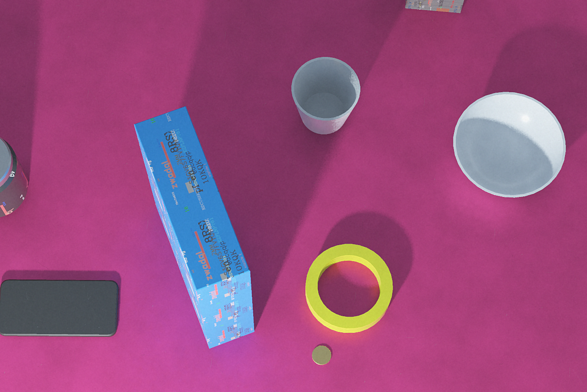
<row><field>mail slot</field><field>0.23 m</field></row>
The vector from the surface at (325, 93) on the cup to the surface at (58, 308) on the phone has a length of 0.43 m.
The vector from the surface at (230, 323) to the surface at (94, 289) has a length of 0.19 m.
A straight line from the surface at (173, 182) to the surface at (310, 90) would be 0.36 m long.
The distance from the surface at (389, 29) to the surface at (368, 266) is 0.32 m.
